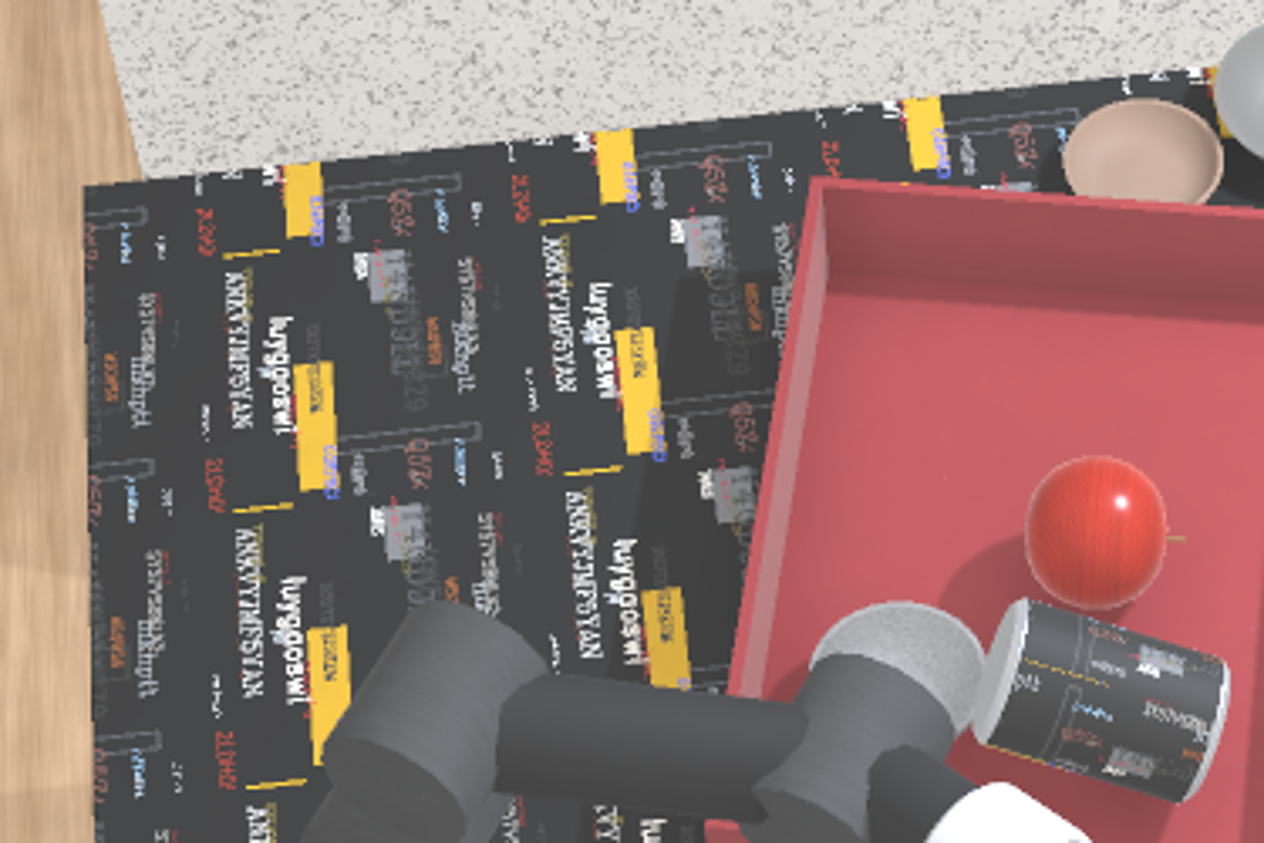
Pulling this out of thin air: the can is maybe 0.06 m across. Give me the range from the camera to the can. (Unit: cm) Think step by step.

Real span ~ 7.3 cm
Opposite edges: (1080, 774), (1124, 629)
Apparent span = sqrt((1124 - 1080)**2 + (774 - 629)**2) = 152 px
Focal length ~ 4750 px
Distance = focal length * real span / apparent span = 4750 * 7.3 / 152 = 228.1 cm
